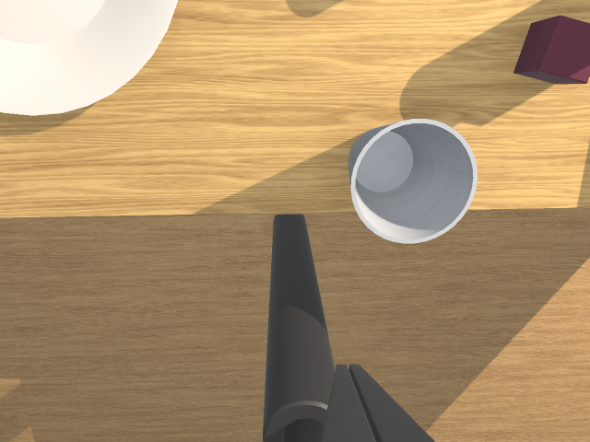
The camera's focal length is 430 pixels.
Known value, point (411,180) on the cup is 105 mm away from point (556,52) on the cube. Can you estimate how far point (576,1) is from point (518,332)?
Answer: 865 mm.
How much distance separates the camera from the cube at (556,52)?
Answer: 238 mm.
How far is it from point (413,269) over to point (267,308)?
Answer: 322 mm.
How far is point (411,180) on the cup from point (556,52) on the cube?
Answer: 105 mm.
